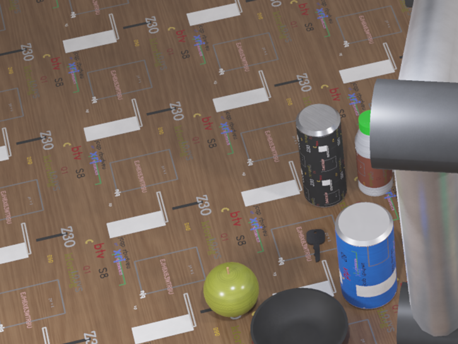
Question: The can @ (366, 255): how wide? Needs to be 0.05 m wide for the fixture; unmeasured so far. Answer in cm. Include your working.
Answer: Depth ≈ 211.4 cm
Edge pixels: (338, 257), (394, 253)
Size in the image = √((394 − 338)² + (257 − 253)²) = 56 px
Focal length ≈ 1860 px
Physical size = depth × size in the image ÷ focal length = 211.4 × 56 ÷ 1860 = 6.4 cm
